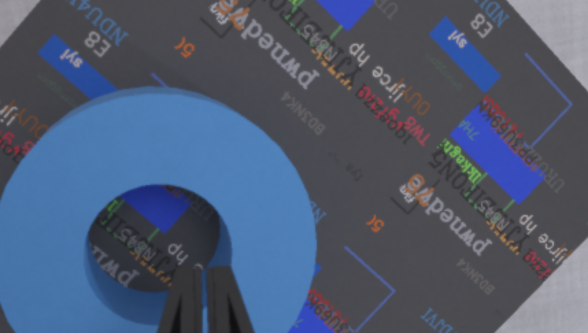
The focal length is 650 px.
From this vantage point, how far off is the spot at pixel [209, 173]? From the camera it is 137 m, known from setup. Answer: 137 m can't be right. It looks like about 137 millimetres.
